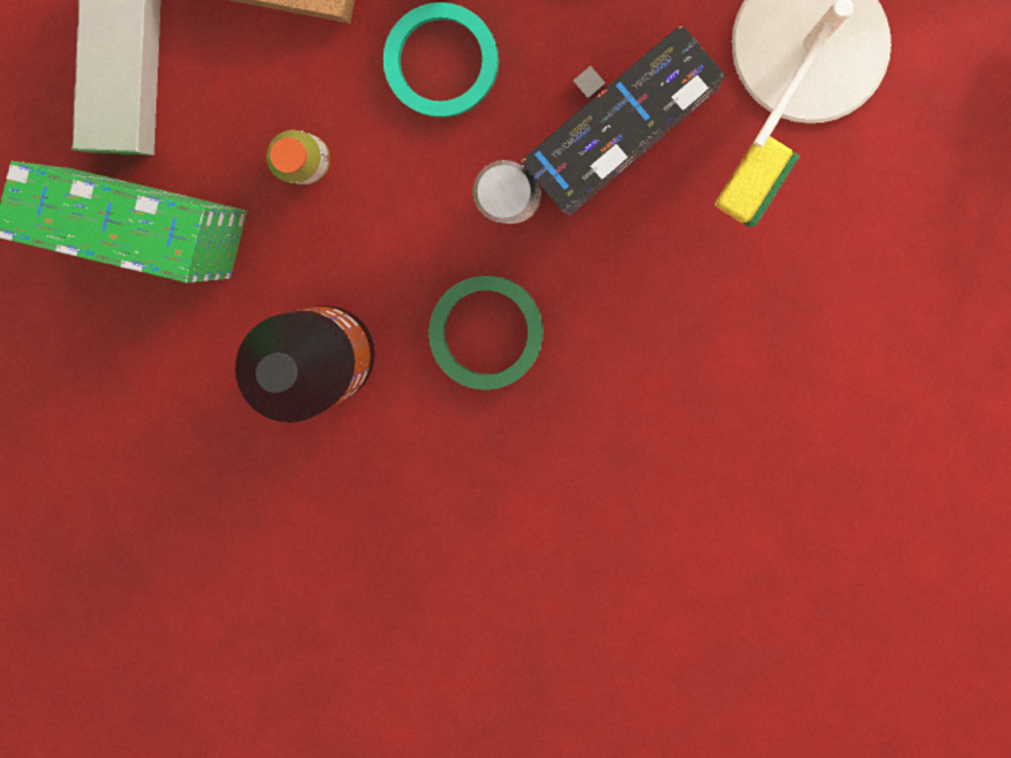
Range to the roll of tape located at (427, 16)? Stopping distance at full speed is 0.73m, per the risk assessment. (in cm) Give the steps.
Physical span ~ 10.1 cm
Opposite edges: (384, 59), (497, 59)
Span in pixels = 497 - 384 = 113 px
Focal length ~ 2450 px
Depth = focal length * physical span / span in pixels = 2450 * 10.1 / 113 = 219.0 cm
